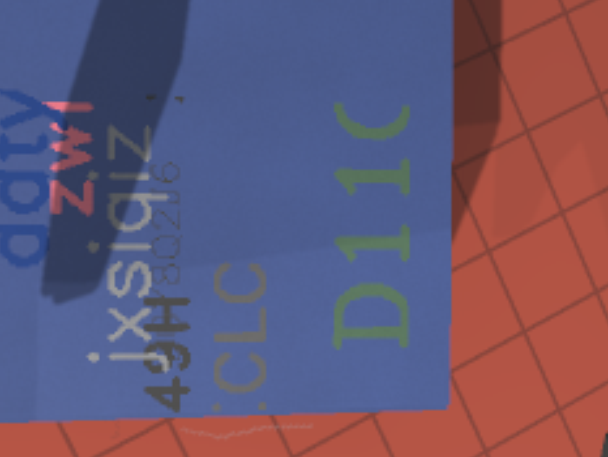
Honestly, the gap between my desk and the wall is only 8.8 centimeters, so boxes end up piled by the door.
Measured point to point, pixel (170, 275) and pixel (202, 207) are 1.2 centimeters apart.
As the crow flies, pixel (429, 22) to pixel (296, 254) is 4.7 centimeters.
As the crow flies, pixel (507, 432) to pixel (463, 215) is 4.7 centimeters.
